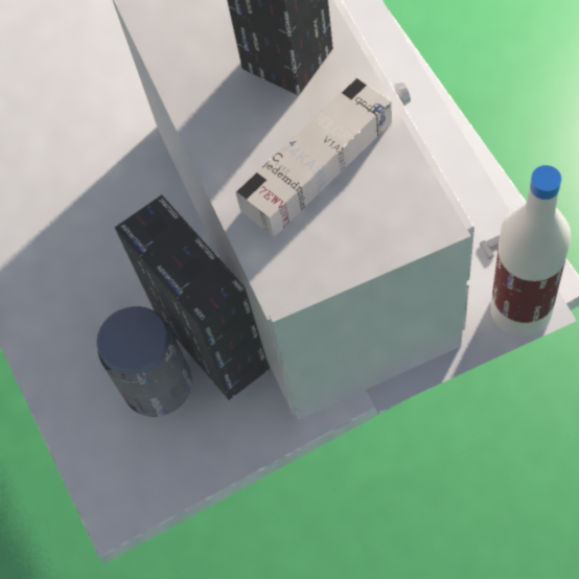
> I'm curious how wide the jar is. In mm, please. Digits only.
79
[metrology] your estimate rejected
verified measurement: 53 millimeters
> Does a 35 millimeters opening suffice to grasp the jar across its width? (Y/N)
N
